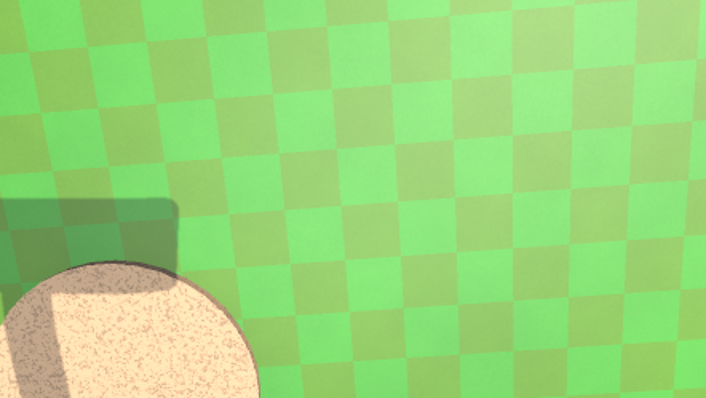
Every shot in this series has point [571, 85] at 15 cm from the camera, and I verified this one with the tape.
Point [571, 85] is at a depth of 15 cm.
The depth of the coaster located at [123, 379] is 16 cm.
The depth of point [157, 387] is 16.1 cm.
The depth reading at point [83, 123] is 15 cm.
